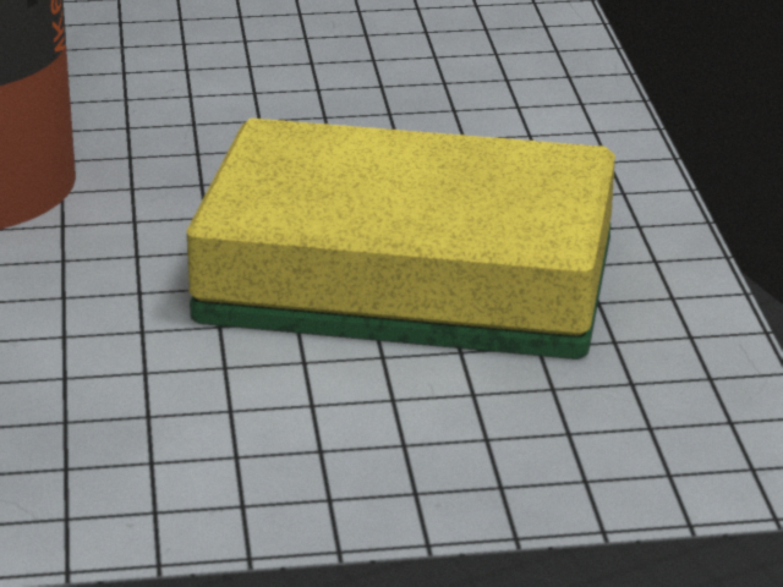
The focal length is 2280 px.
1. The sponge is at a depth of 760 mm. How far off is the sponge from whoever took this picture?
760 mm
